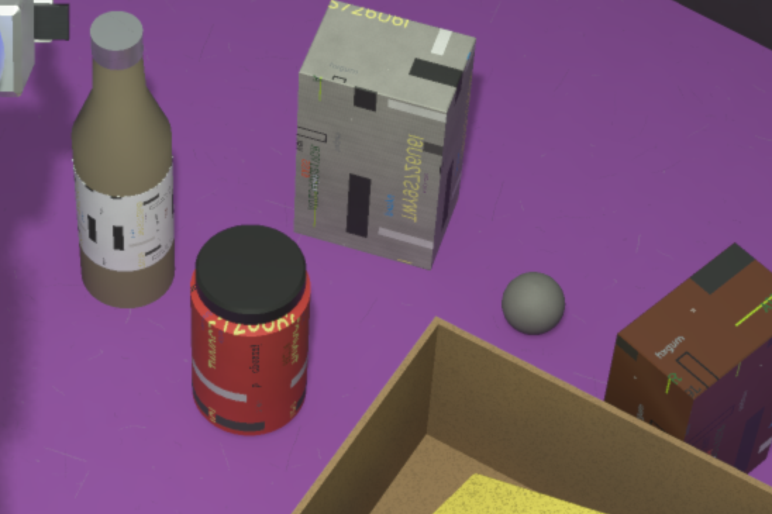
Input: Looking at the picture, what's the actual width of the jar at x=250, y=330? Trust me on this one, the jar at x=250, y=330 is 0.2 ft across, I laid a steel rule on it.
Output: 0.2 ft
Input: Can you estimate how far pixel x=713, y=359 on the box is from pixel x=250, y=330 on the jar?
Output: approx. 0.8 ft
